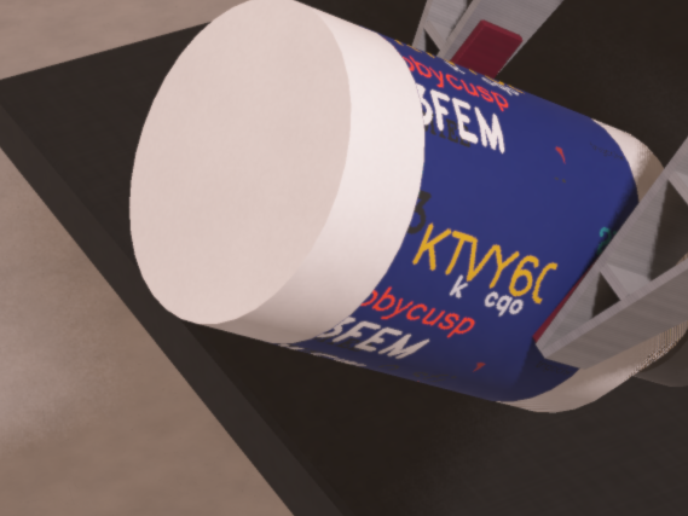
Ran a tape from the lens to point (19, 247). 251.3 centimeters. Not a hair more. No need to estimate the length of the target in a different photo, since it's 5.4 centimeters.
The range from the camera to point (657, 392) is 64.8 centimeters.
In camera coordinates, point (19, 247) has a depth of 251.3 centimeters.
